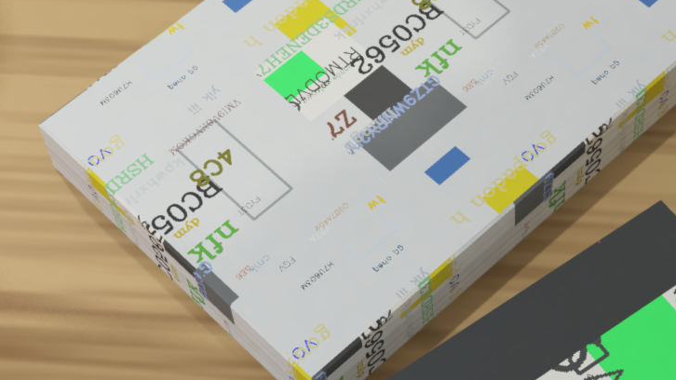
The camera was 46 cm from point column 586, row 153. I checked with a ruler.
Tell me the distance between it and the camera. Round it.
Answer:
46 cm
